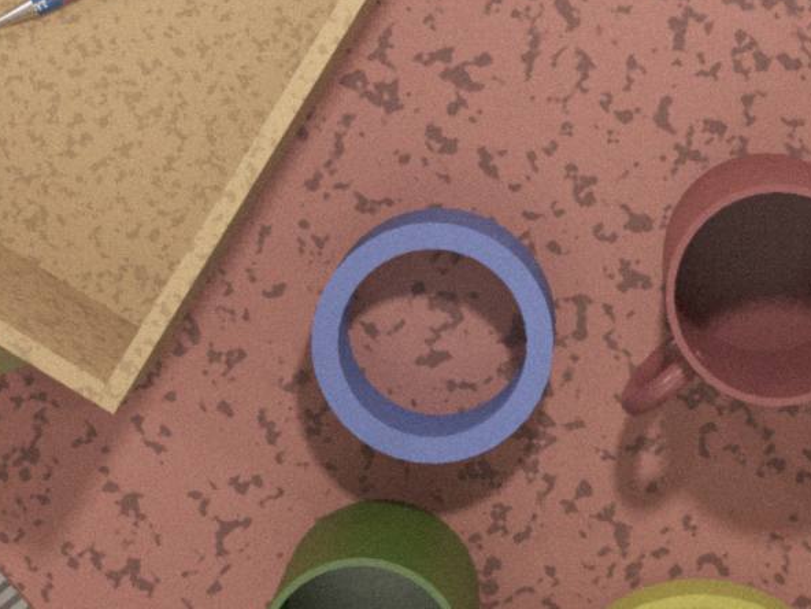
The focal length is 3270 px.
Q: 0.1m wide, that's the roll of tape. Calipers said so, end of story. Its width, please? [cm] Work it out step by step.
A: Actual size ≈ 10.0 cm (given)
So the width is 10.0 cm.
